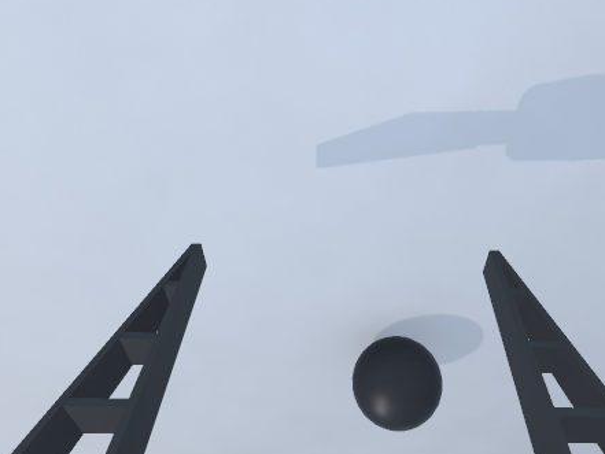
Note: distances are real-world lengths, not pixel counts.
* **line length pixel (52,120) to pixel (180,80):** 1.8 inches
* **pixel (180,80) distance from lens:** 5.7 inches
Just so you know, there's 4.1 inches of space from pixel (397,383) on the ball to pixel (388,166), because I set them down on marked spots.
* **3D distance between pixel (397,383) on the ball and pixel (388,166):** 4.1 inches
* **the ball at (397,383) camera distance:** 8.3 inches
